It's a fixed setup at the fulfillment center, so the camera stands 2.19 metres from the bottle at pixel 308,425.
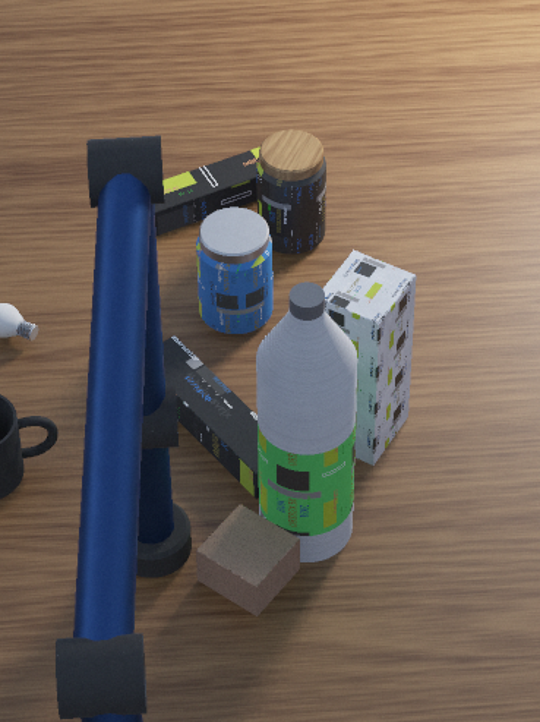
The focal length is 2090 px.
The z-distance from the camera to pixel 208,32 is 3.01 metres.
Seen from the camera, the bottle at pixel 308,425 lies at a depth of 2.19 metres.
